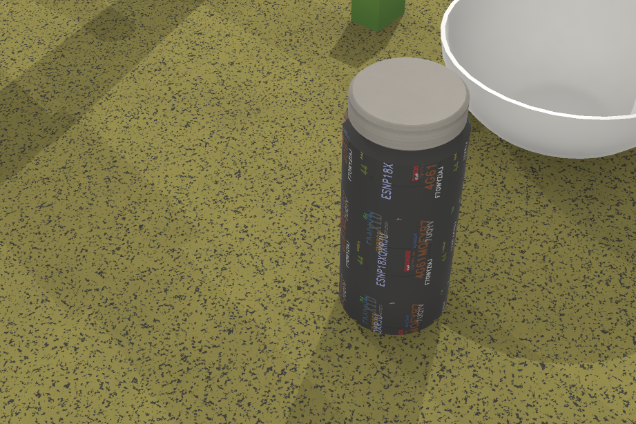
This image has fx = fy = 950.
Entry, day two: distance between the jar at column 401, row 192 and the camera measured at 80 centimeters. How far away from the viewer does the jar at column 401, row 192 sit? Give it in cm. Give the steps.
Distance from the camera ≈ 80.0 cm, as given
There's nothing to calculate: the depth is 80.0 cm.
